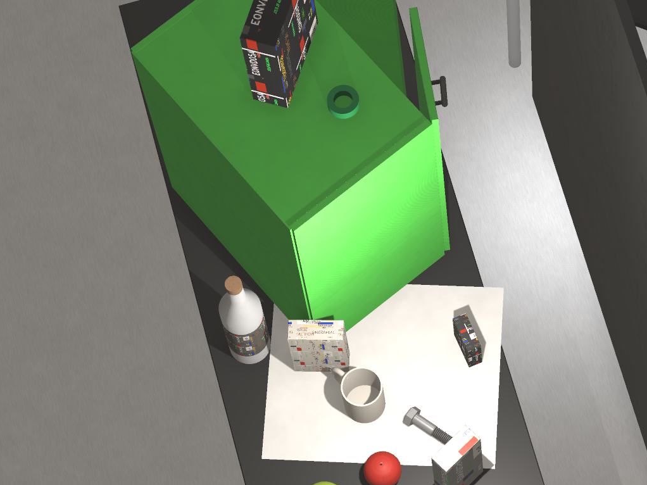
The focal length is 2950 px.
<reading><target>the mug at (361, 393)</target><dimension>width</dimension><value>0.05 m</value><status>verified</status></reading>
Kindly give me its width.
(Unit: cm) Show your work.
True span = 5.0 cm, as given
There's nothing to calculate: the width is 5.0 cm.
